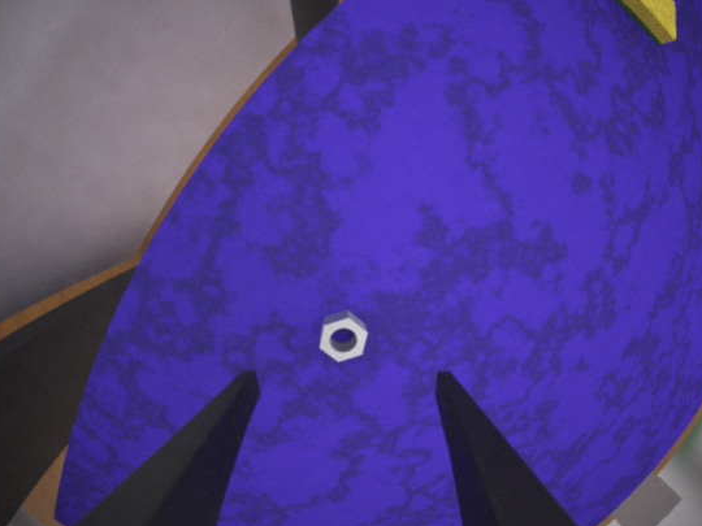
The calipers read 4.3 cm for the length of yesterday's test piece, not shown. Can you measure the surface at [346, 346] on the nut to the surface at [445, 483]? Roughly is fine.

18 cm

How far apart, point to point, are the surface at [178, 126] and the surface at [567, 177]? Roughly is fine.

89 cm

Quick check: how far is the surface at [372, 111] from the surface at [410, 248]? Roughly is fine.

8 cm

